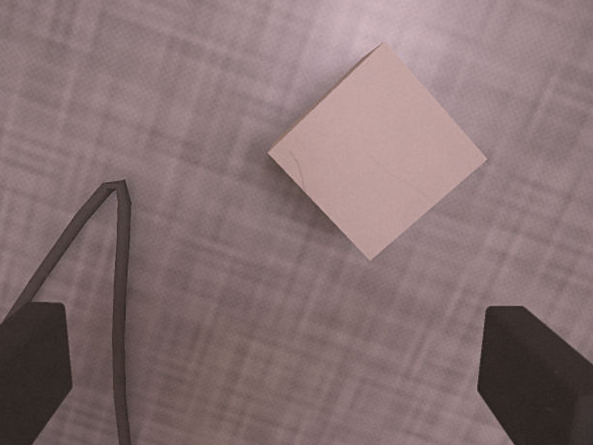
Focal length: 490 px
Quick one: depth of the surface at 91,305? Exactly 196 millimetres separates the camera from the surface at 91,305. 196 millimetres
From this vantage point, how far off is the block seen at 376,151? 139 millimetres
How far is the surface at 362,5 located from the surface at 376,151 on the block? 65 millimetres
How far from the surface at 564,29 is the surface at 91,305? 205 millimetres
